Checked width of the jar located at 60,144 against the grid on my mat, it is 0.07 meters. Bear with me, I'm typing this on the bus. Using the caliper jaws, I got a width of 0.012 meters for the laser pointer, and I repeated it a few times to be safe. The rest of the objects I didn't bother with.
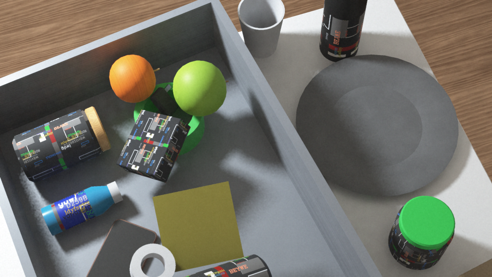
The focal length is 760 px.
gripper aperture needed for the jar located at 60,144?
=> The answer is 0.07 meters.
